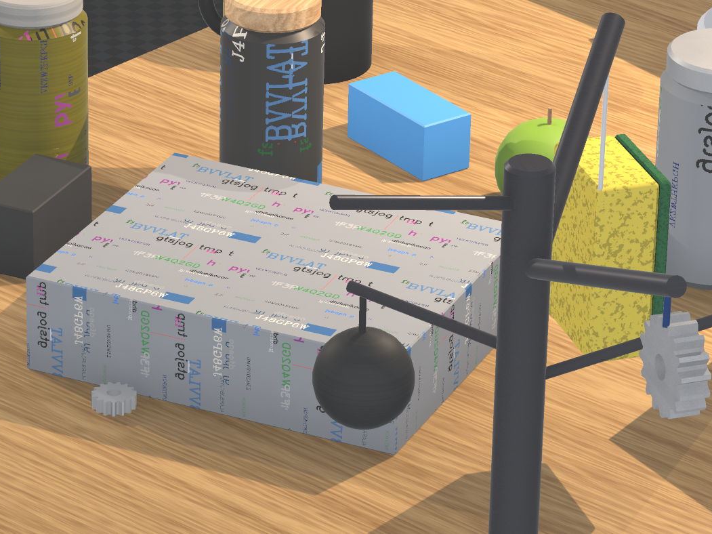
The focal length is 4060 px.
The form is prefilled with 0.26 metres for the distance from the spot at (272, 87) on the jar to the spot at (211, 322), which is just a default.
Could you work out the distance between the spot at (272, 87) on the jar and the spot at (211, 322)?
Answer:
Approximately 0.25 metres.
